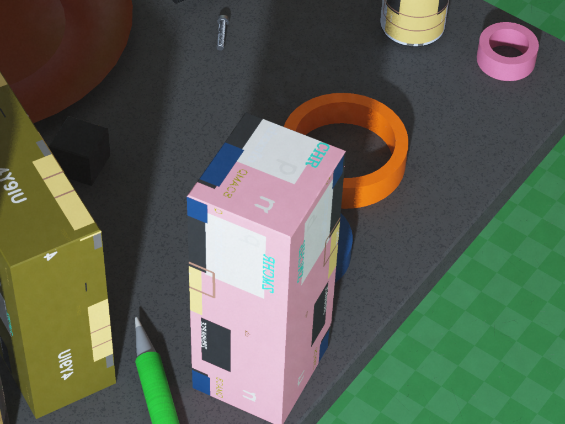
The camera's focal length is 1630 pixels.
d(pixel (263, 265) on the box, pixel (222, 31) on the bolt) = 396 mm
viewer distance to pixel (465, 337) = 2270 mm
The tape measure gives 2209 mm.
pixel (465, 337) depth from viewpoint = 2209 mm
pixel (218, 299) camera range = 987 mm
